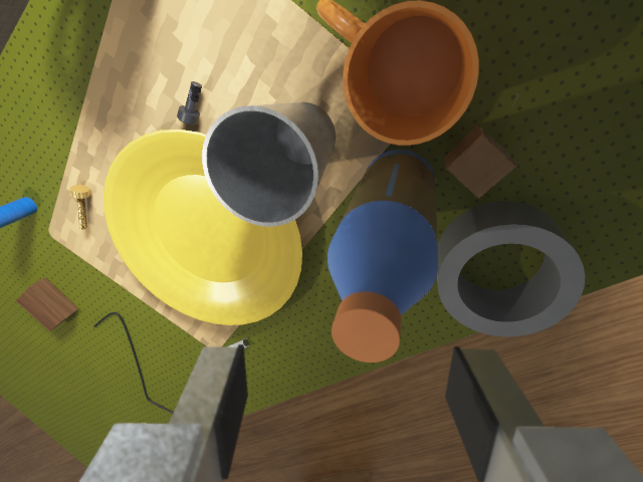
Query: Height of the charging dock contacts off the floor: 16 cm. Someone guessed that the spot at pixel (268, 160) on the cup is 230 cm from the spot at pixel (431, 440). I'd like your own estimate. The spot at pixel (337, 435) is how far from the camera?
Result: 162 cm.
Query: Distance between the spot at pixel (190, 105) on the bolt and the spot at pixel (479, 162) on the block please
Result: 25 cm.
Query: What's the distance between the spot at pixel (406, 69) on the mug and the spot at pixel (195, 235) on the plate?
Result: 27 cm.
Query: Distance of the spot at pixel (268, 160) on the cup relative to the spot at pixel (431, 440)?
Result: 152 cm.
